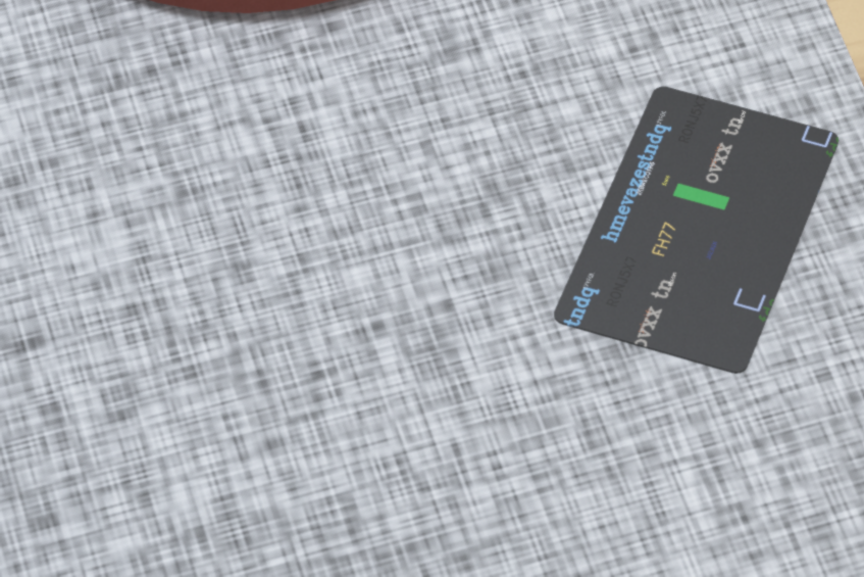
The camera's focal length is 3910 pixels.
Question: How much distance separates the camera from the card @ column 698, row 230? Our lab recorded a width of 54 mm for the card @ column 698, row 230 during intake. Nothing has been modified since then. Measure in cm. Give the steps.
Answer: Real size = 5.4 cm (as stated)
Endpoints: (608, 191), (787, 265)
Apparent size = √((787 - 608)² + (265 - 191)²) = 194 px
Distance from the camera = focal length · real size / apparent size = 3910 · 5.4 / 194 = 108.8 cm
